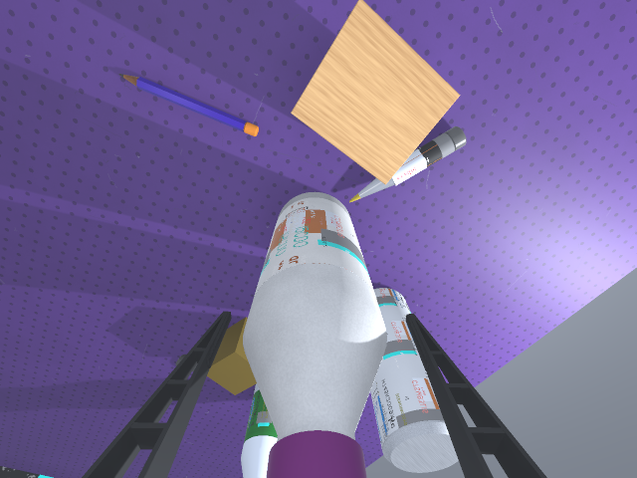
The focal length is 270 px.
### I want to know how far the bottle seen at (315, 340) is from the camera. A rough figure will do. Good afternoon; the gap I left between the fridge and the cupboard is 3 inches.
4 inches

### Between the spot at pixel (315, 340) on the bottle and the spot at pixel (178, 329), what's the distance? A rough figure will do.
10 inches

